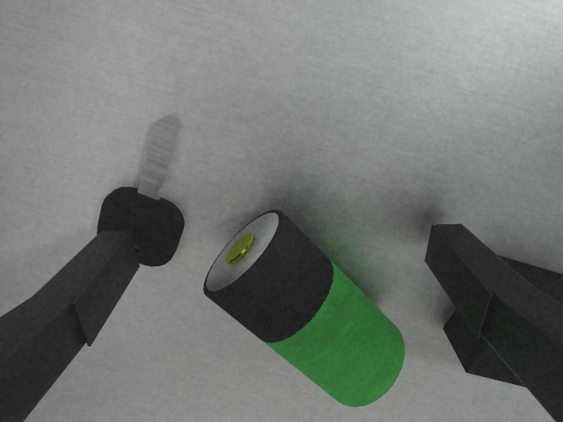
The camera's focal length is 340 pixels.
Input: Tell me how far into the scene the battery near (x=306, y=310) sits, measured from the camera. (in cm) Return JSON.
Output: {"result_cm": 9.3}
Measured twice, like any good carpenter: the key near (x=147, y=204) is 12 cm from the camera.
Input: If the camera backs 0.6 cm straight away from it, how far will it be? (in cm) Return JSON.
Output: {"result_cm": 12.6}
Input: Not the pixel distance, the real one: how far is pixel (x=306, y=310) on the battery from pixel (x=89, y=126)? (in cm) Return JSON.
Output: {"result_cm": 9}
